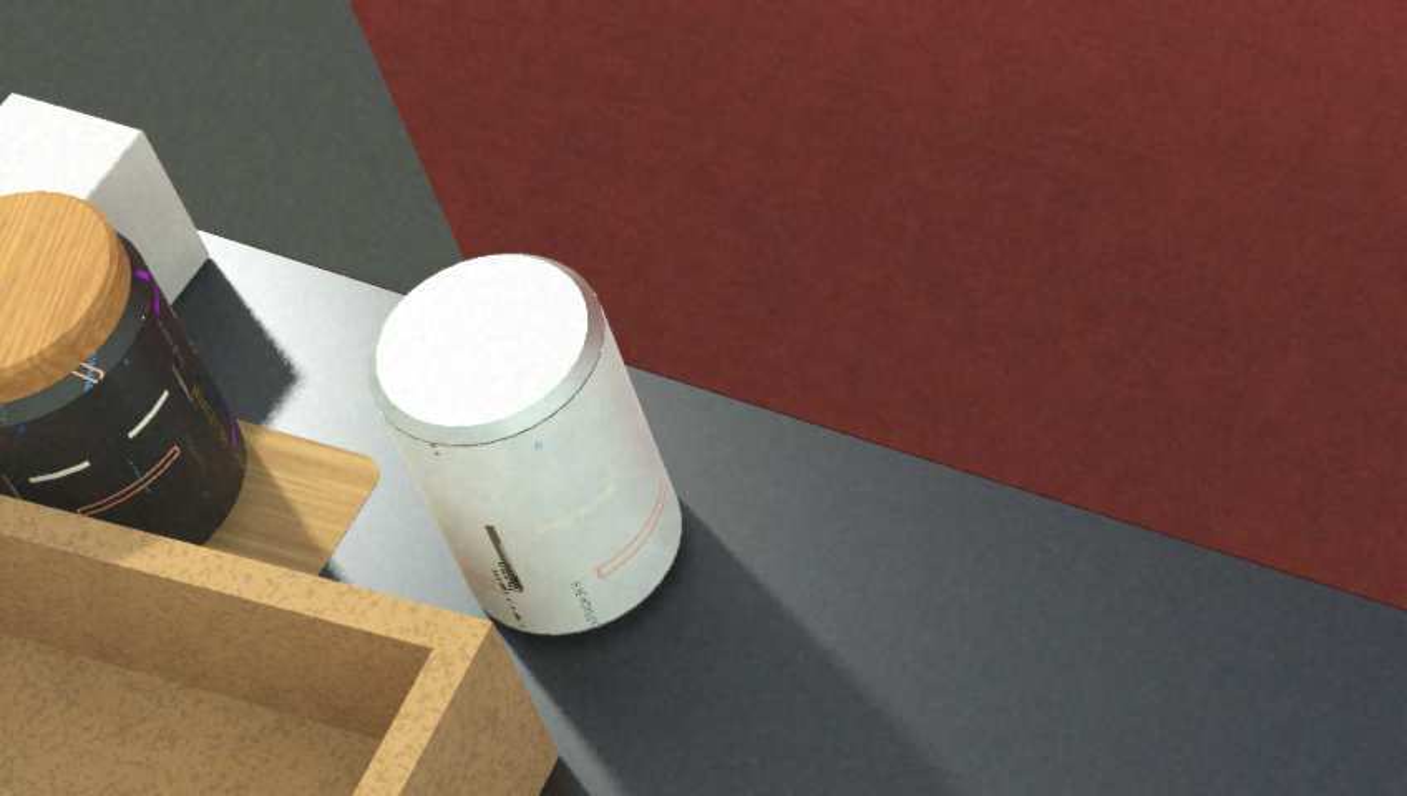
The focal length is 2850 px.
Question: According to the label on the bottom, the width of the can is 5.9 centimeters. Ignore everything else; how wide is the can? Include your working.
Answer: Real size ≈ 5.9 cm (as stated)
Answer: 5.9 cm
